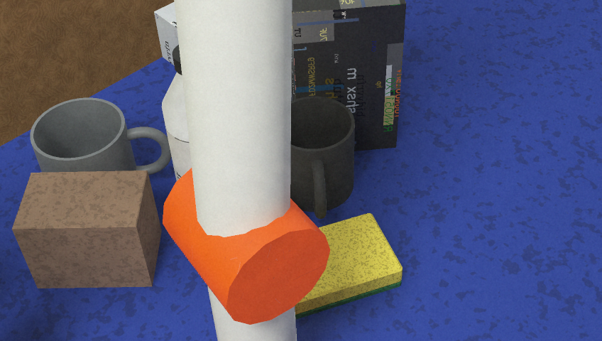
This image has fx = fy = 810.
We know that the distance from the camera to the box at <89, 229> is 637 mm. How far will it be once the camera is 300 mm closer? 337 mm
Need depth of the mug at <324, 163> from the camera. 702 mm
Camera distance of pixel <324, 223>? 734 mm
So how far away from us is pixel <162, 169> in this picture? 760 mm
